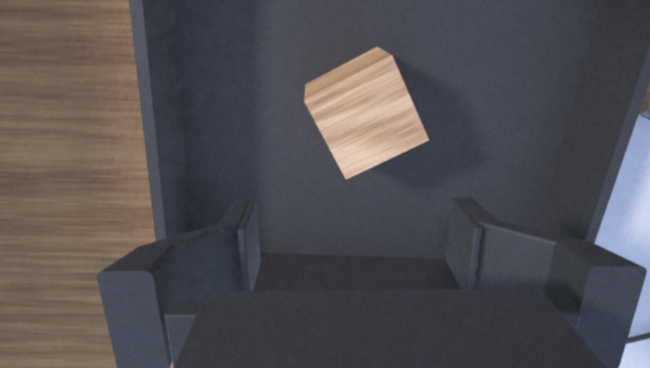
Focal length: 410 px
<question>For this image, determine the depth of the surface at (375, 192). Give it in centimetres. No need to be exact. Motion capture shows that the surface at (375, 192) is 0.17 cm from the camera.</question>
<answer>That 0.17 cm doesn't fit this picture. I'd estimate 24 cm.</answer>
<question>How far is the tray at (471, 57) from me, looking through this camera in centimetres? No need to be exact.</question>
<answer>21 cm.</answer>
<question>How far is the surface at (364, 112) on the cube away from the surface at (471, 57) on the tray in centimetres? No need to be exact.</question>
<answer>7 cm.</answer>
